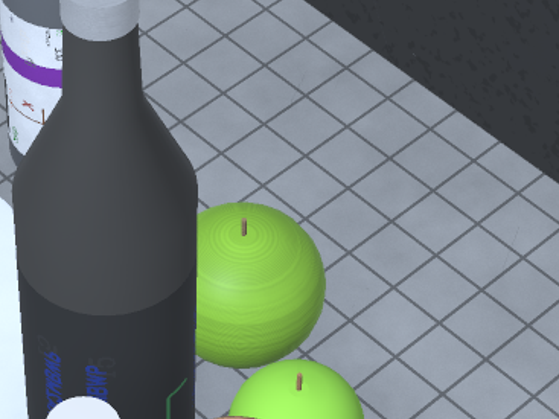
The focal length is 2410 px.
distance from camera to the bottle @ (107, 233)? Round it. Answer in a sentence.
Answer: Seen from the camera, the bottle @ (107, 233) lies at a depth of 95 cm.
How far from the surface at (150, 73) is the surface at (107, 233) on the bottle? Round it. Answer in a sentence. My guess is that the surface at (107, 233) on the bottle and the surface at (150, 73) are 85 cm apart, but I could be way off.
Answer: The distance from the surface at (107, 233) on the bottle to the surface at (150, 73) is 35 cm.
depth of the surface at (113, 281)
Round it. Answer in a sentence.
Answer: The distance between the lens and the surface at (113, 281) is 97 cm.
